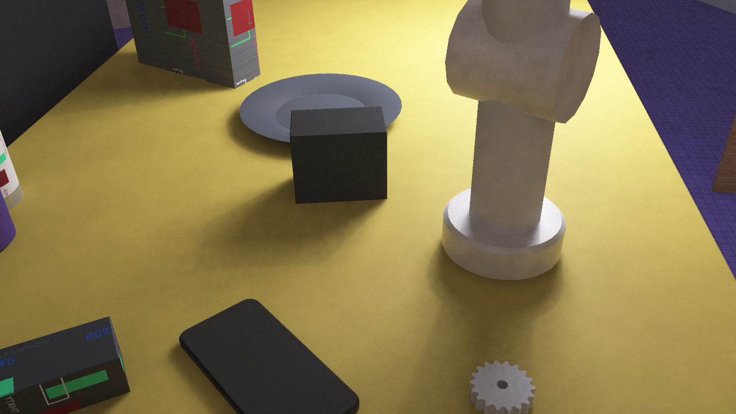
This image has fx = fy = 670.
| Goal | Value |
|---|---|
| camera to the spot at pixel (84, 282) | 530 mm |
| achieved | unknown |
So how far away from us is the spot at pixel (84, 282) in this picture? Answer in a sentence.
It's 578 mm away.

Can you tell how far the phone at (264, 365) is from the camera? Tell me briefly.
Estimated at 484 mm.

